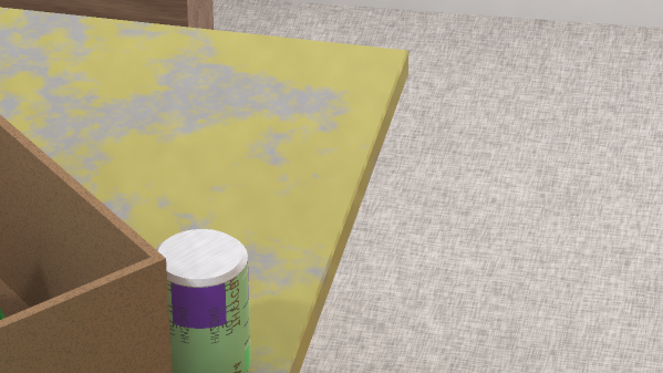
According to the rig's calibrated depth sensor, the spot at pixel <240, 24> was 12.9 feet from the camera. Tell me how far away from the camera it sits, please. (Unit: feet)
The camera is 12.9 feet from the spot at pixel <240, 24>.
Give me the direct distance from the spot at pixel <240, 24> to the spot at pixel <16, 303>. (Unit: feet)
I get 6.7 feet.
